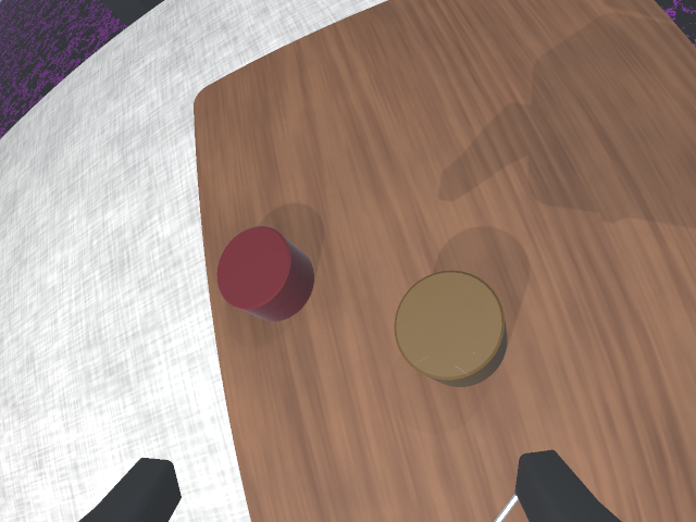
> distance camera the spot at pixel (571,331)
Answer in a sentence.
The spot at pixel (571,331) sits about 9 inches away.
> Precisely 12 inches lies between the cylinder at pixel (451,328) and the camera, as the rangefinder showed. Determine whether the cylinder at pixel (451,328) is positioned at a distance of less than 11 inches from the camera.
no
